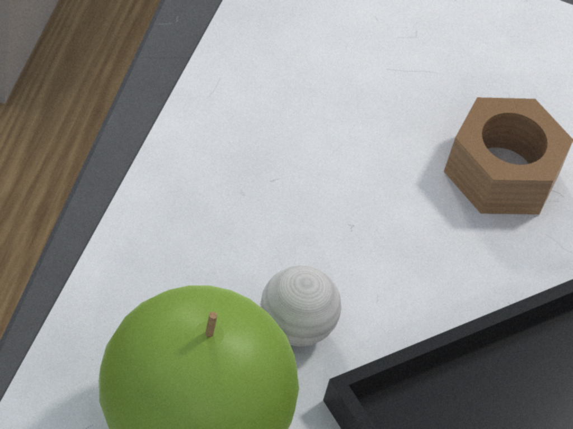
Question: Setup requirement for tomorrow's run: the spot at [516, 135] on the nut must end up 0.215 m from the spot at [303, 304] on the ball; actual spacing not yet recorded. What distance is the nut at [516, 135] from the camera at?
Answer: Estimated at 0.724 m.

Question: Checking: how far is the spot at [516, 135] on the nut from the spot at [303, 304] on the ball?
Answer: Around 0.128 m, point to point.

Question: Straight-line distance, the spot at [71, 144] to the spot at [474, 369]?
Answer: I get 1.262 m.

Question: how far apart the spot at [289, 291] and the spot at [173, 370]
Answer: ~0.072 m

